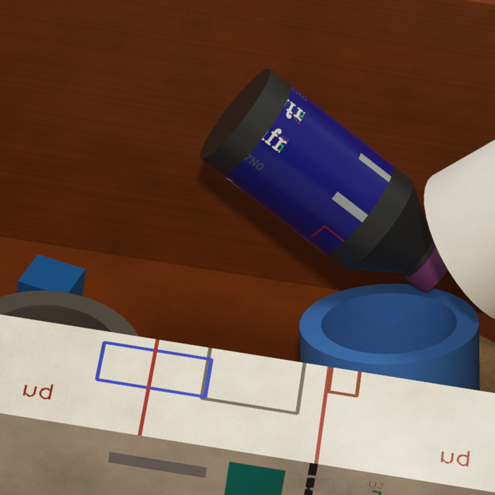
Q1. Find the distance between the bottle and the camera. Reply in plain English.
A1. The bottle sits about 5.4 feet away.

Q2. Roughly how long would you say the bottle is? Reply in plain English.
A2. around 0.5 feet

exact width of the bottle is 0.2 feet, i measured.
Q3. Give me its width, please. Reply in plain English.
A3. 0.2 feet

